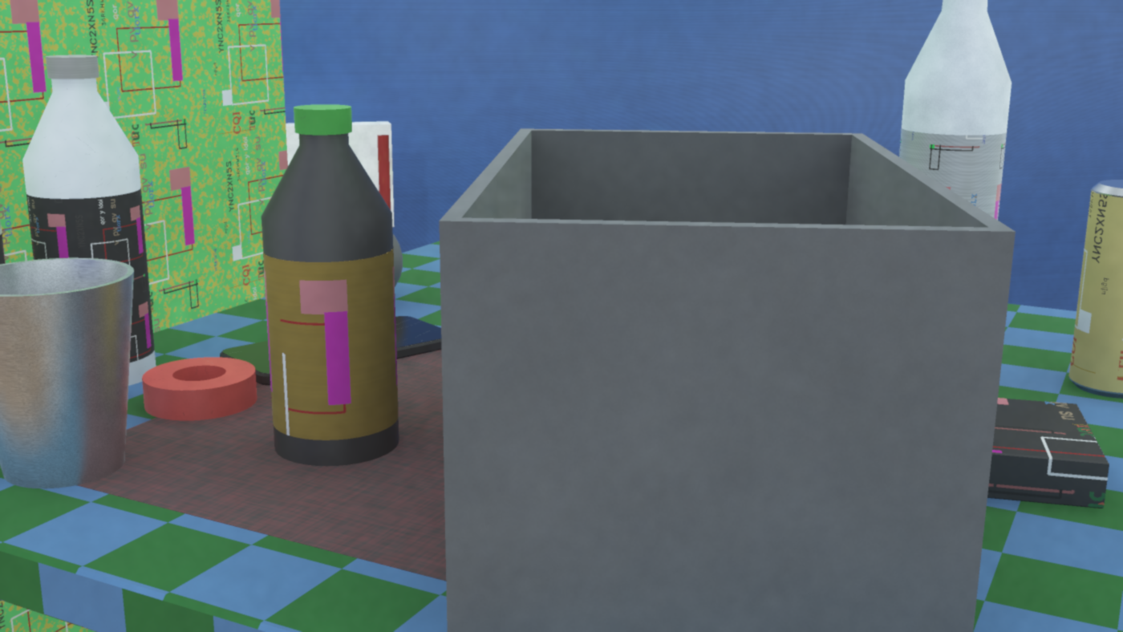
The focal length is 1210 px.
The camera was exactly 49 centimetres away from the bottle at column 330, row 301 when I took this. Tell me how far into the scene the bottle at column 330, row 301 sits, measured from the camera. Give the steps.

Depth ≈ 49.0 cm (given)
There's nothing to calculate: the depth is 49.0 cm.
